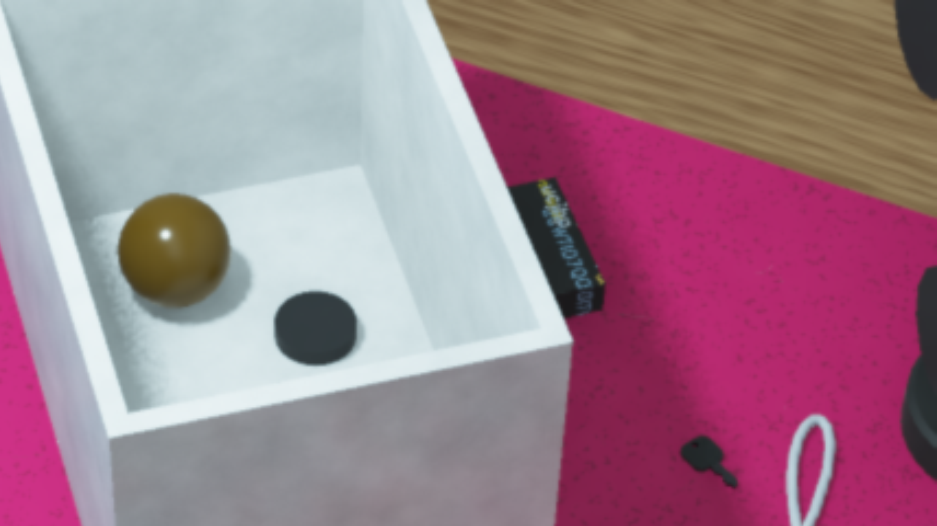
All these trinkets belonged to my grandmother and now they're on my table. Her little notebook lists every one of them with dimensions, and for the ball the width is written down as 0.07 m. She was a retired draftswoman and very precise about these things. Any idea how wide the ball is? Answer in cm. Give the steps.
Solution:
True span ≈ 7.0 cm, as given
Answer: 7.0 cm
